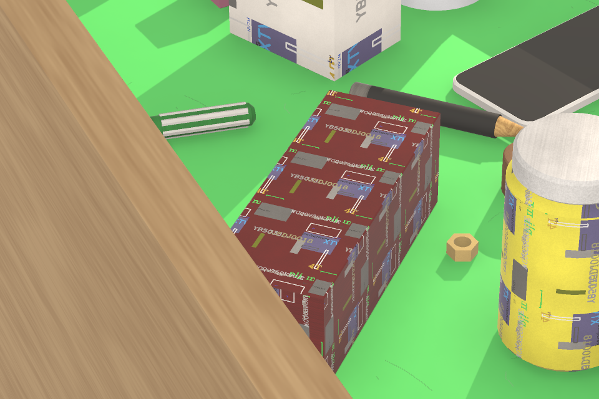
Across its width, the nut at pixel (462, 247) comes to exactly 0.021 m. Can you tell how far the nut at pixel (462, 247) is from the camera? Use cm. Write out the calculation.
Actual span ~ 2.1 cm (as stated)
Endpoints: (446, 247), (478, 247)
Span in the image = 478 - 446 = 32 px
Focal length ~ 2110 px
Distance from the camera = focal length * actual span / span in the image = 2110 * 2.1 / 32 = 138.5 cm
